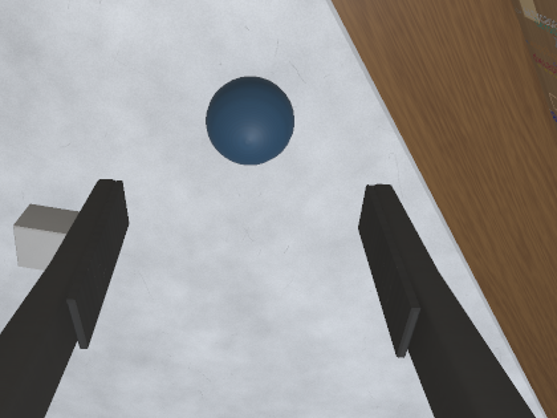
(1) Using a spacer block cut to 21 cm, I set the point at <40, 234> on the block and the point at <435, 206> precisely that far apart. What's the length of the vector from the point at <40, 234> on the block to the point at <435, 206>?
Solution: That's given as 21 cm.
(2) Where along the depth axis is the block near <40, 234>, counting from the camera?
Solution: That's 23.4 cm.
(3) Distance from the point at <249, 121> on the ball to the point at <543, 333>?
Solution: I get 160.5 cm.
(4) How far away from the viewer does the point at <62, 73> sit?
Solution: That's 20.3 cm.
